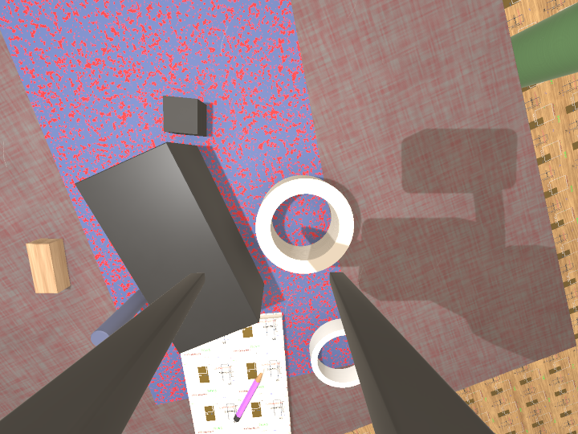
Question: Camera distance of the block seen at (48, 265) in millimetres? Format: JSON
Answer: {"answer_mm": 317}

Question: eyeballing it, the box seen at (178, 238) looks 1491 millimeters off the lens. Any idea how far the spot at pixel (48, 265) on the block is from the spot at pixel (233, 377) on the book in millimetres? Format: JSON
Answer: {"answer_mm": 275}

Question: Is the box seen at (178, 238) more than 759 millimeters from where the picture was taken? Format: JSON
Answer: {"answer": false}

